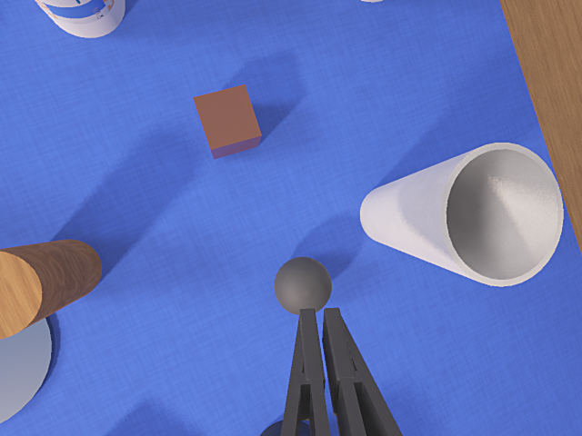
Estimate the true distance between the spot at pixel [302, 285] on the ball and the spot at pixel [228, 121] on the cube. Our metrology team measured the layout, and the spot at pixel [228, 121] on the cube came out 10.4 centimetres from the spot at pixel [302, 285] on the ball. 10.4 centimetres
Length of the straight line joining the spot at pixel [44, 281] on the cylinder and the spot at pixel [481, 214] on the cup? about 21.9 centimetres
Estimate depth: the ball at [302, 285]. about 17.9 centimetres
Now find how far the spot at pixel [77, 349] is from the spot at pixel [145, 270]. about 6.2 centimetres
